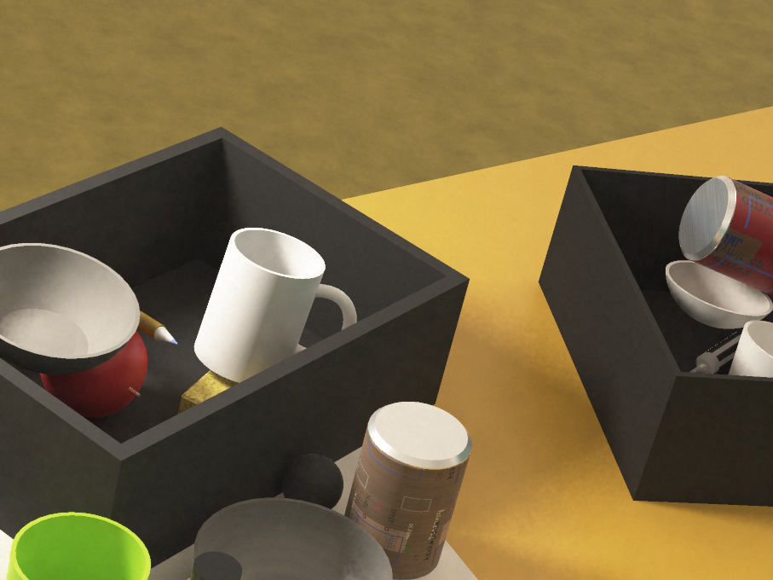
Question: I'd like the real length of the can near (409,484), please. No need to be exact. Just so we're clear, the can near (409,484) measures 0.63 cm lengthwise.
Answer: I think there's been a mix-up: it looks like 11 cm, not 0.63 cm.

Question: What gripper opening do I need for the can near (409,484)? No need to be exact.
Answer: 7 cm.

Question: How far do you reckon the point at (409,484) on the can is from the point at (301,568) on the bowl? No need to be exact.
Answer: 10 cm.

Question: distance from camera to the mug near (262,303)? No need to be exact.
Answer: 163 cm.

